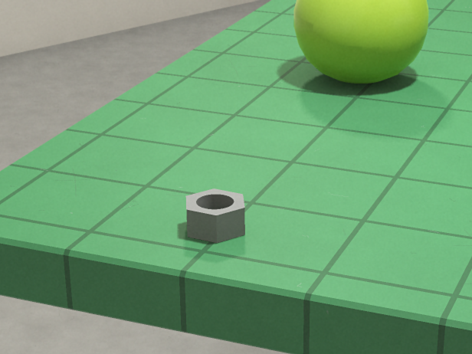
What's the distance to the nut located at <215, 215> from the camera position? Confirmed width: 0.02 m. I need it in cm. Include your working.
True span = 2.0 cm (your figure)
Edge pixels: (187, 215), (244, 215)
Apparent span = 244 − 187 = 57 px
Focal length ≈ 1140 px
Distance from the camera = focal length × true span ÷ apparent span = 1140 × 2.0 ÷ 57 = 40.0 cm
